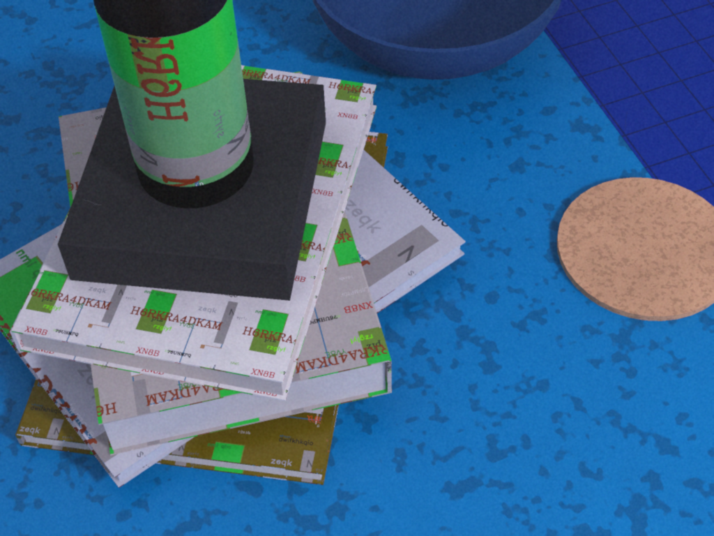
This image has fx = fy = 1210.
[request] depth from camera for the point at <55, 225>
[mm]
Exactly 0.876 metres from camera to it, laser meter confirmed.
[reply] 876 millimetres
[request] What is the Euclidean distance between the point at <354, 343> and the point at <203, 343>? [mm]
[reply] 91 millimetres
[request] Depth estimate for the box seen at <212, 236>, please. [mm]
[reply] 705 millimetres
